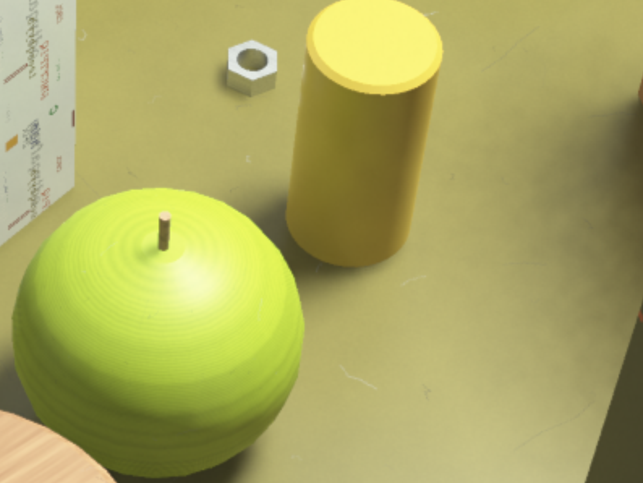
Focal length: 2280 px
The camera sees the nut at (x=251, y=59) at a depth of 60.9 cm.
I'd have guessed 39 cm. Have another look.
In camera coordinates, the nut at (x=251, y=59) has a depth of 60.9 cm.
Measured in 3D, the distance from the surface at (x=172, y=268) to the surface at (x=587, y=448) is 11.7 cm.
